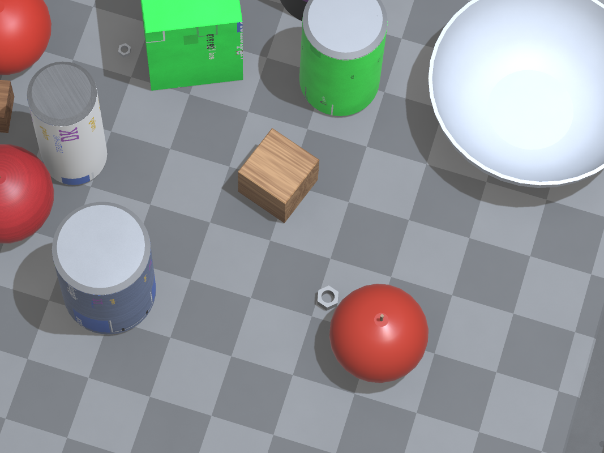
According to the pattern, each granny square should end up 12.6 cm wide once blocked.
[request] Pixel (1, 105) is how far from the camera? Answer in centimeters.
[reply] ~177 cm
